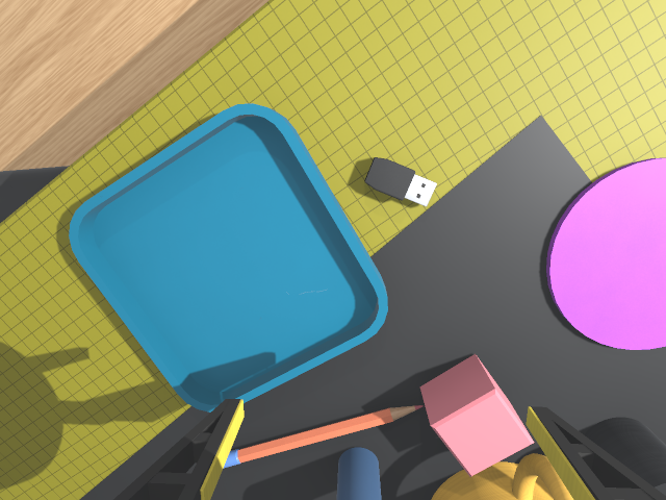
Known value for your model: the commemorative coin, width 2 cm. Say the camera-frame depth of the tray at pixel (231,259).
21.4 cm.
